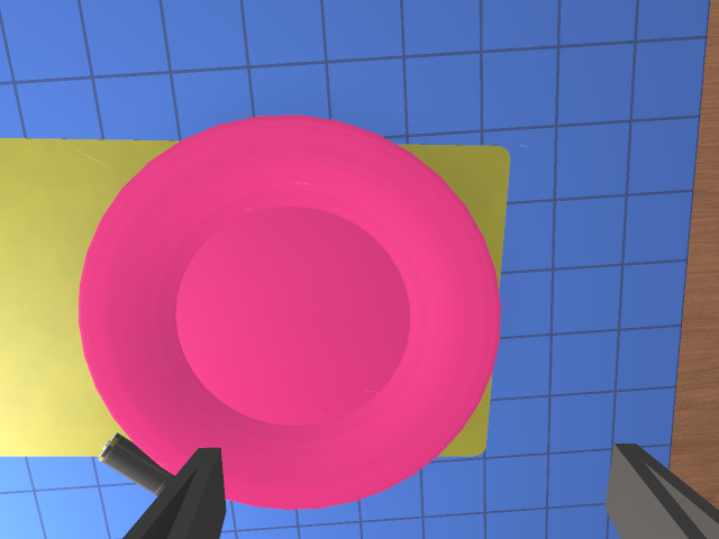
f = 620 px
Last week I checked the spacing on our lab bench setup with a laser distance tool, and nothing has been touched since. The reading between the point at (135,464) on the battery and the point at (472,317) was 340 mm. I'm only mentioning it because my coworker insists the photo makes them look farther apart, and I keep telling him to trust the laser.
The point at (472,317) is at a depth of 553 mm.
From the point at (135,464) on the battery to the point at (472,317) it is 340 mm.
